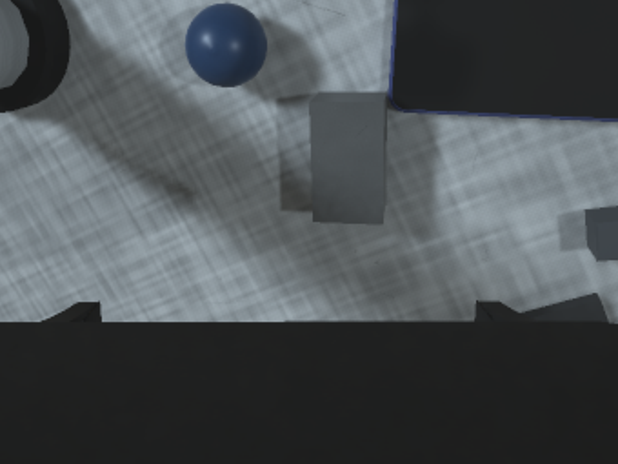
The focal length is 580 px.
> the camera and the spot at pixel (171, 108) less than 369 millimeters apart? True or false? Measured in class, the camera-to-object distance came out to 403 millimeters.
False
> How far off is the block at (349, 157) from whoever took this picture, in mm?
It's 357 millimeters away.
